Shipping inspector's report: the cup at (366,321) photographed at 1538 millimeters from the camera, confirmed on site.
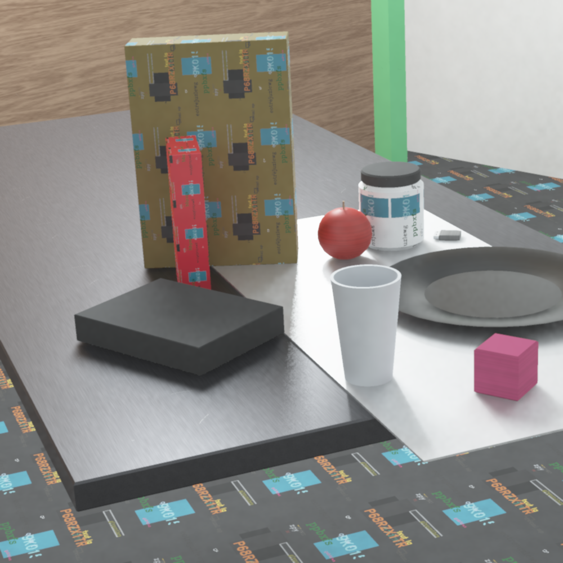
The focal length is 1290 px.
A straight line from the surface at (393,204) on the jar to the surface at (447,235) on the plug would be 123 millimeters long.
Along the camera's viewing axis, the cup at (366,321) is 1538 millimeters out.
